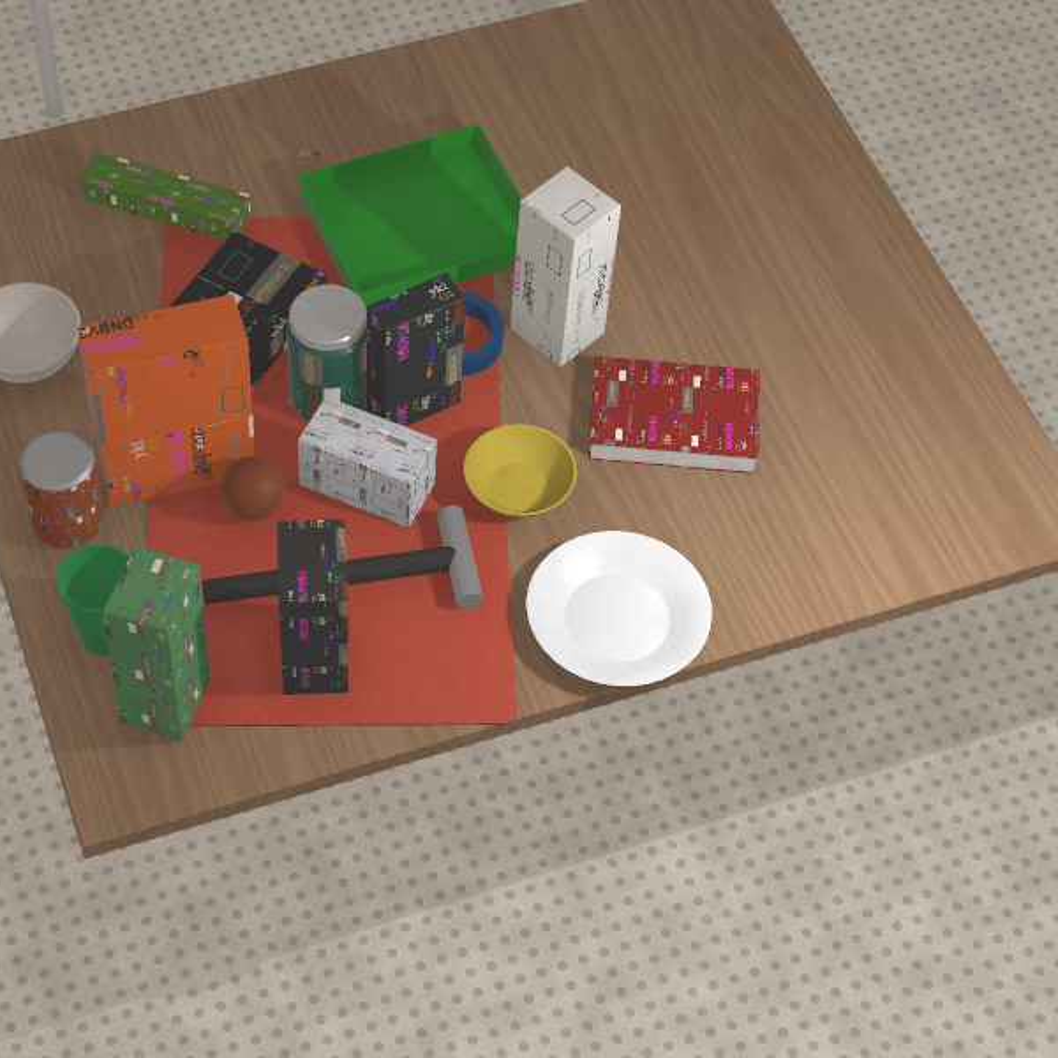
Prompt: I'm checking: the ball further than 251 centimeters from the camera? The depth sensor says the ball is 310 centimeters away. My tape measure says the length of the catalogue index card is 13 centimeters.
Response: yes

